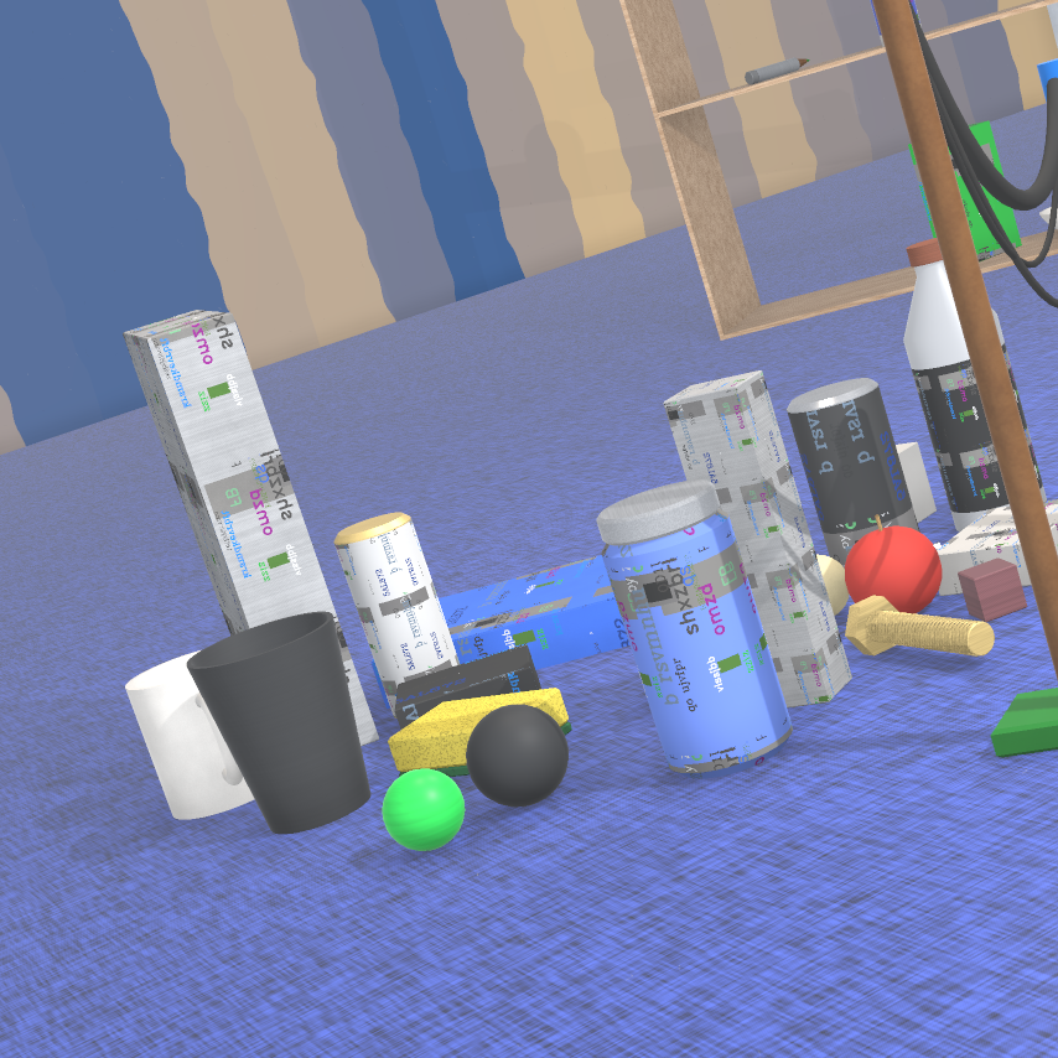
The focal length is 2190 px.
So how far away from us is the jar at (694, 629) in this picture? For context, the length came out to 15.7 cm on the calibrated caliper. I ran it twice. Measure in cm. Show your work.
Physical span ~ 15.7 cm (from the question)
Edge pixels: (650, 489), (738, 770)
Apparent span = sqrt((738 - 650)**2 + (770 - 489)**2) = 294 px
Distance from the camera = focal length * physical span / apparent span = 2190 * 15.7 / 294 = 116.9 cm
